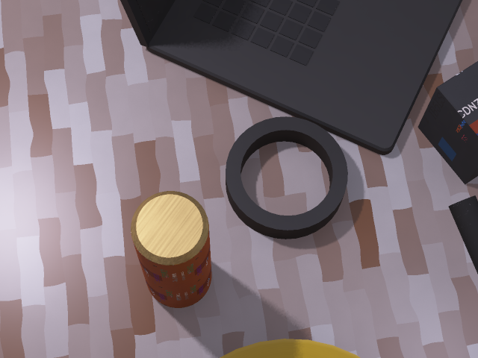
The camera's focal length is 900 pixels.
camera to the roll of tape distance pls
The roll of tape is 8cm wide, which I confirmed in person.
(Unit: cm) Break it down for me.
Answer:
True span = 8.0 cm, as given
Edges: (225, 177), (347, 177)
Span in the image = 347 - 225 = 122 px
Depth = focal length × true span / span in the image = 900 × 8.0 / 122 = 59.0 cm
